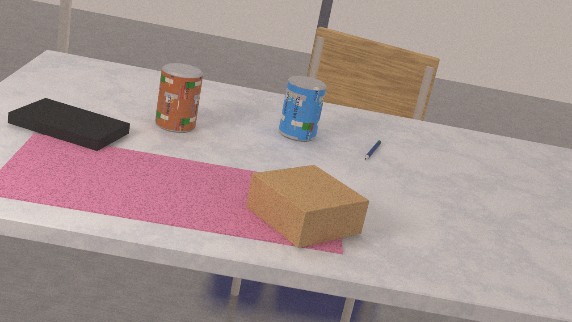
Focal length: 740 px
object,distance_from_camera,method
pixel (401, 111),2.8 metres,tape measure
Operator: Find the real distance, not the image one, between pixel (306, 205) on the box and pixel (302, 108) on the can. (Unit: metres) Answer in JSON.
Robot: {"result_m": 0.452}
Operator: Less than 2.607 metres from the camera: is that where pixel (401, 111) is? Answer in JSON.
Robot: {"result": false}
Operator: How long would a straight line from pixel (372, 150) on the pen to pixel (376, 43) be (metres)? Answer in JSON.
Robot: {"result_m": 1.229}
